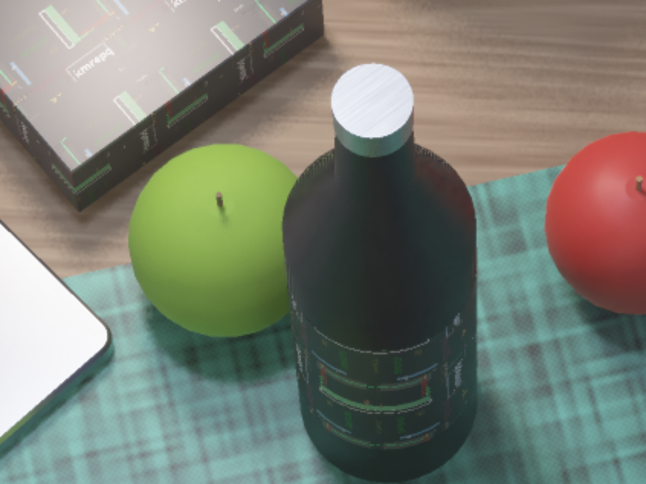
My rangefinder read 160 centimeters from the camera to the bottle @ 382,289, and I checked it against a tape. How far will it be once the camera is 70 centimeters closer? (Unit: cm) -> 90 centimeters
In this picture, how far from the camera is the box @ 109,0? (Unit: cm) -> Around 181 centimeters
